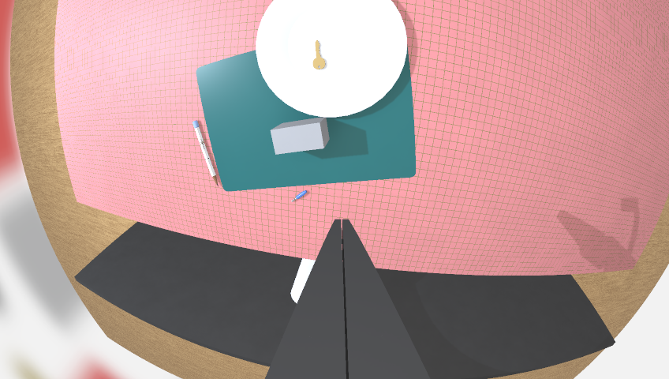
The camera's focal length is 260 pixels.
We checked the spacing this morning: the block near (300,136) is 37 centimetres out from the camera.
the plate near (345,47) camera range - 35.8 centimetres.
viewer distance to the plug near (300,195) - 46.8 centimetres.
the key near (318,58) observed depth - 36.7 centimetres.
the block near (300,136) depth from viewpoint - 37 centimetres.
